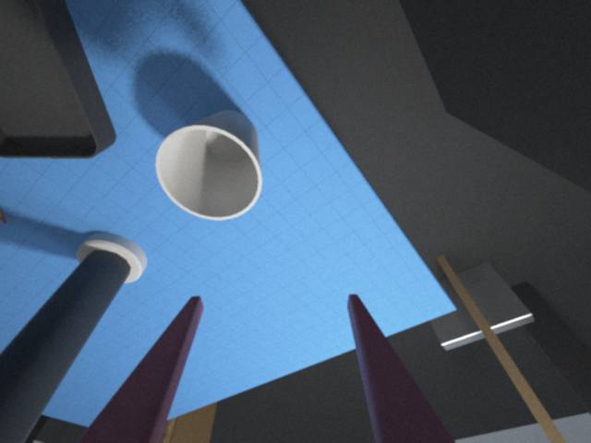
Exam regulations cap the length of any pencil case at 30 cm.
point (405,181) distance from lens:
112 cm.
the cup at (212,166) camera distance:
30 cm.
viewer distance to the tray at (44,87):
27 cm.
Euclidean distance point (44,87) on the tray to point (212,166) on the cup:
18 cm.
